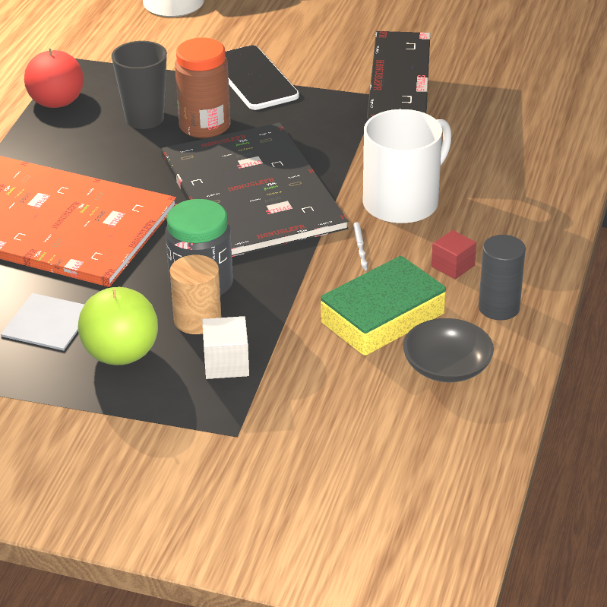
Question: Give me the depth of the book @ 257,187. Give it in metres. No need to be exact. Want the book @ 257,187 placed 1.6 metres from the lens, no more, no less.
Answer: ~1.8 metres

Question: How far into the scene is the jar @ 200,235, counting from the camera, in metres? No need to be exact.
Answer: ~1.6 metres

